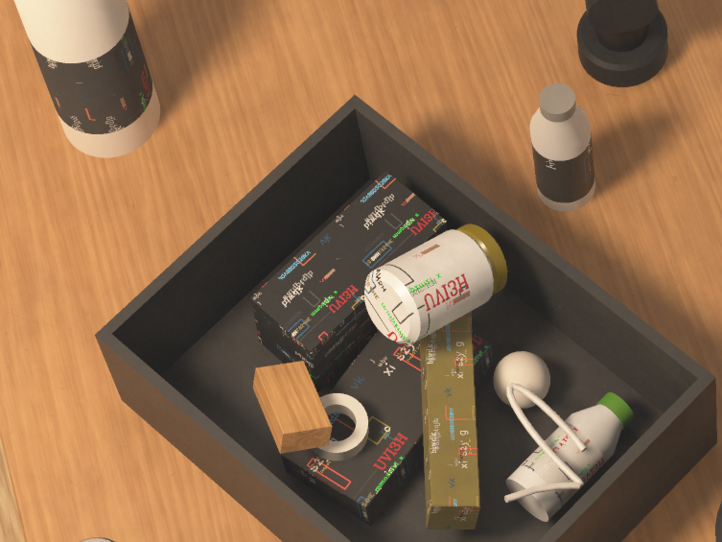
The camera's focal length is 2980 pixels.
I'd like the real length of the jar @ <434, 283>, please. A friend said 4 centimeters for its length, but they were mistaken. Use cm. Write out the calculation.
Depth ≈ 239.3 cm
Endpoints: (371, 319), (499, 247)
Span in the image = √((499 - 371)² + (319 - 247)²) = 147 px
True span = depth · span in the image / focal length = 239.3 · 147 / 2980 = 11.8 cm
